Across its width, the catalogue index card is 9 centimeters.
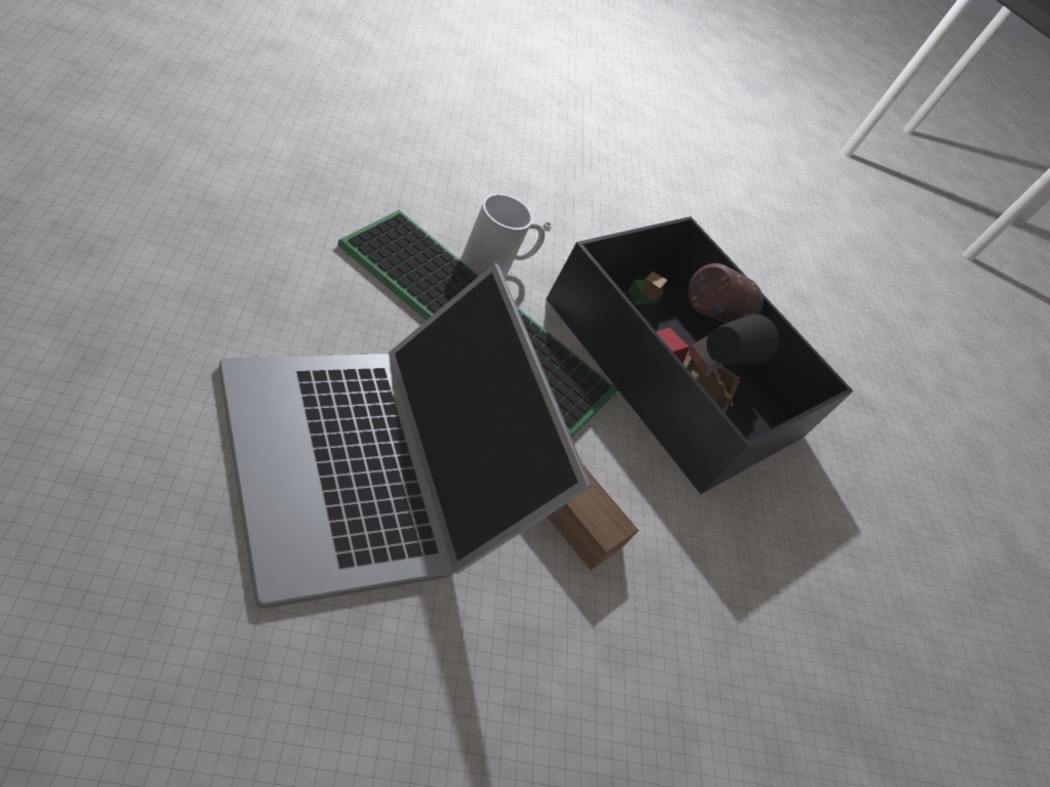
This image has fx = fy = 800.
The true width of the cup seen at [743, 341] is 7 centimeters.
